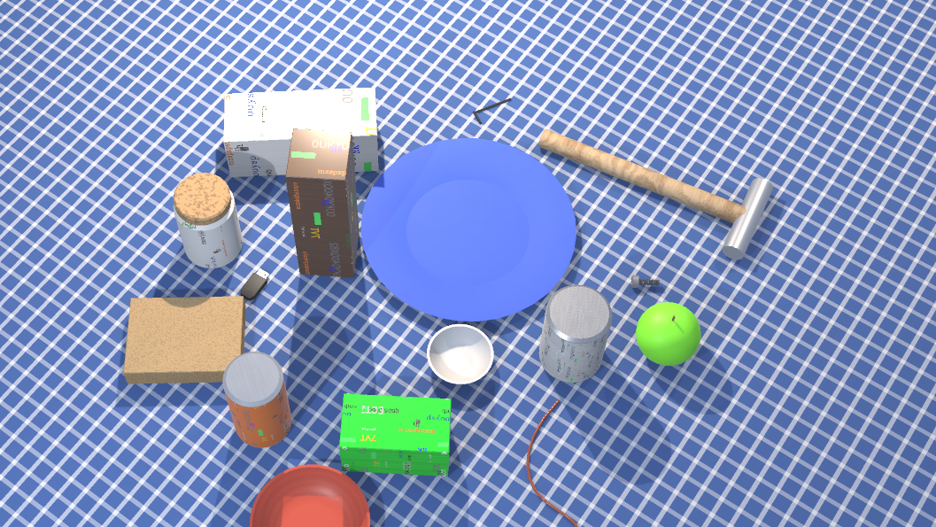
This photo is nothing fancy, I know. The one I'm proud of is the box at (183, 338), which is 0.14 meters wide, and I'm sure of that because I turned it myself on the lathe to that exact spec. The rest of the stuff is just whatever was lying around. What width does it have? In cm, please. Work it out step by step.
Actual span = 14.0 cm (given)
So the width is 14.0 cm.
